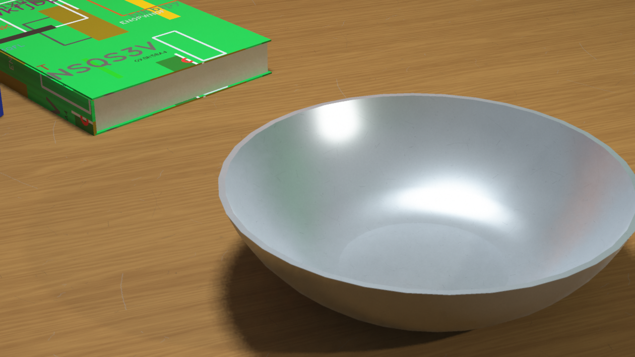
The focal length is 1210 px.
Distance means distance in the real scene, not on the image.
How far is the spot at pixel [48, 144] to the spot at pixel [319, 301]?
24.5 cm
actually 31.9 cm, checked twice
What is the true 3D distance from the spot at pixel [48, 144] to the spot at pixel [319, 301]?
31.9 cm
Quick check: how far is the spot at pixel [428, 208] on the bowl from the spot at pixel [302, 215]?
8.5 cm
